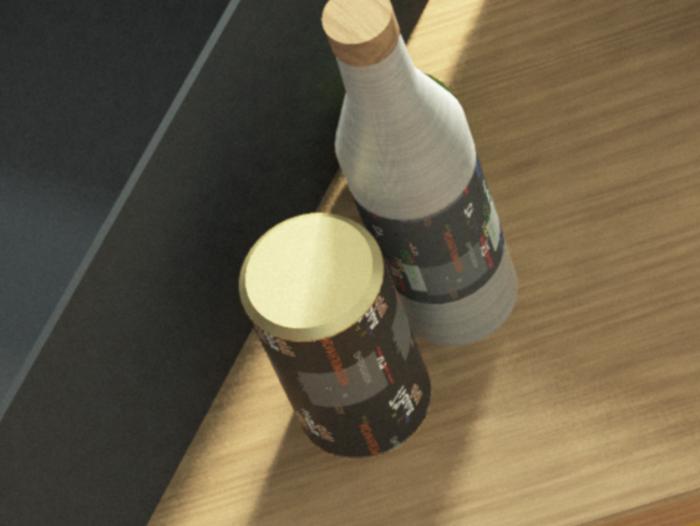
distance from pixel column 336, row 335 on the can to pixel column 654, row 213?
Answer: Approx. 0.7 feet.
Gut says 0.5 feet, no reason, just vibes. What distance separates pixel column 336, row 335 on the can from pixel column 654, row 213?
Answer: Approx. 0.7 feet.
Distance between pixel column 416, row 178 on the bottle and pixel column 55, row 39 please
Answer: Approx. 1.1 feet.
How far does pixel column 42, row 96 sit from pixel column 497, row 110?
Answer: Approx. 0.8 feet.
